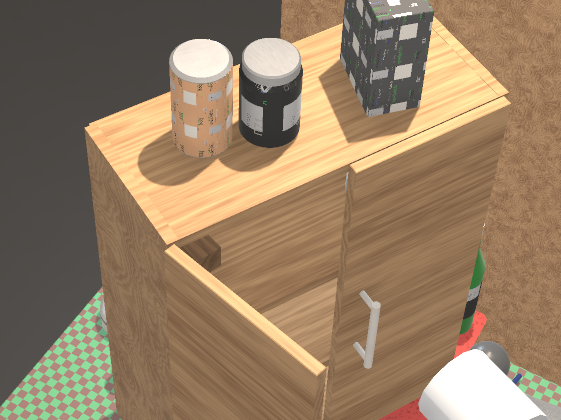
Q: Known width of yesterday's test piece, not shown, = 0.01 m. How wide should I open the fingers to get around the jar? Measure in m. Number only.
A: 0.07
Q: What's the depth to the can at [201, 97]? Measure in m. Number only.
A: 1.41
